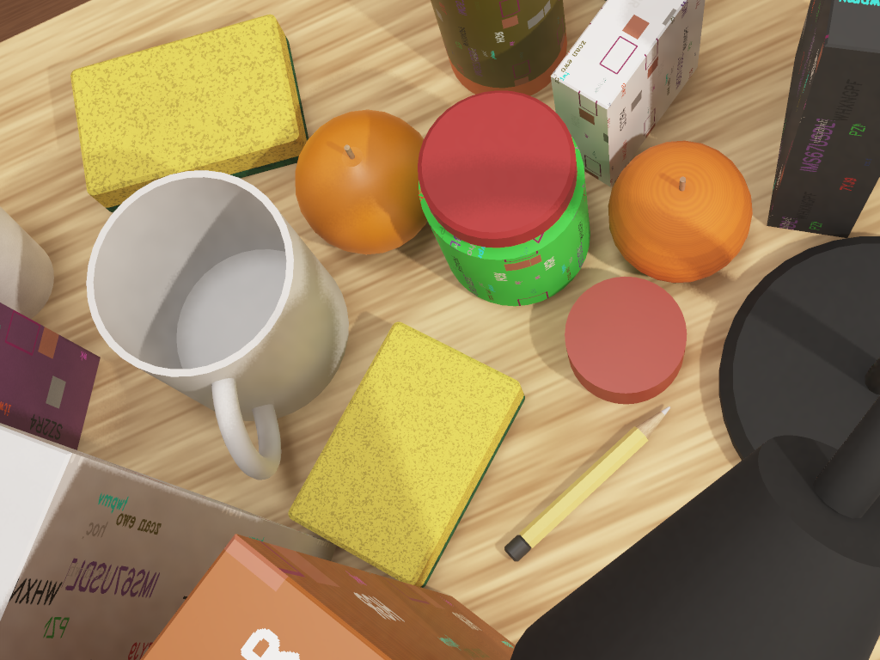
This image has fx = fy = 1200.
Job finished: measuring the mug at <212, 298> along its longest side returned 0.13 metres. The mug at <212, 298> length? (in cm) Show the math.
True span ≈ 13.0 cm, as given
So the length is 13.0 cm.
